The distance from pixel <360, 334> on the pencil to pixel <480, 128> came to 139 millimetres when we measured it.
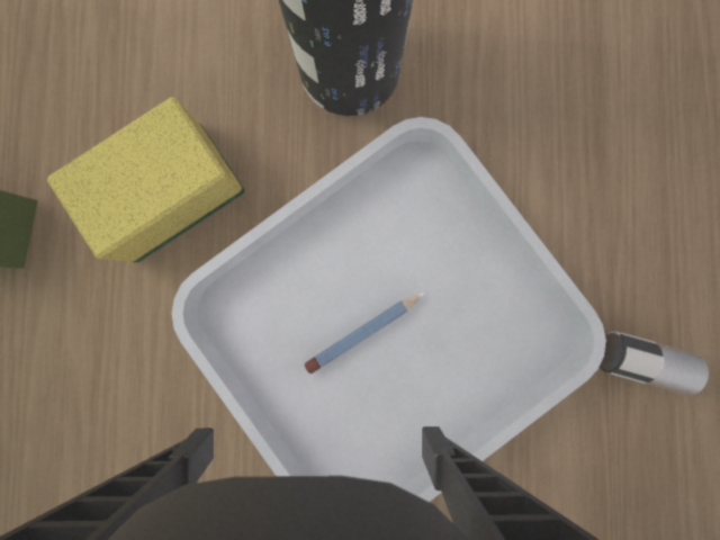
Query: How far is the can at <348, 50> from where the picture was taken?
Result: 166 millimetres
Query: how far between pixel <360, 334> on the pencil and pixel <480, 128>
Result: 139 millimetres
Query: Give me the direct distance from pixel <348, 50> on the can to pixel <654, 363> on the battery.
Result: 213 millimetres
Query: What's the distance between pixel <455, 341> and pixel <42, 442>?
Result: 241 millimetres
